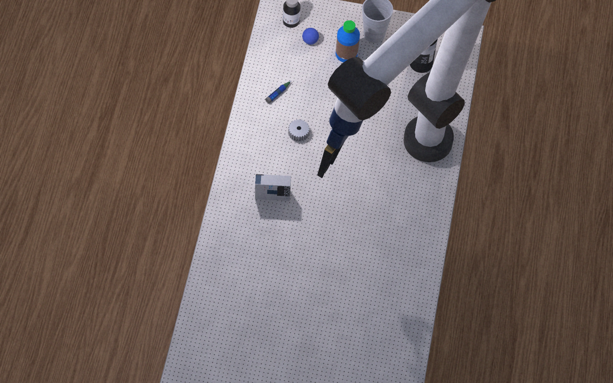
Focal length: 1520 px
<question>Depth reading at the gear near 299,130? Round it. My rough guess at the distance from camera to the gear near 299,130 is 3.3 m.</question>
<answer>Maybe 3.7 m.</answer>
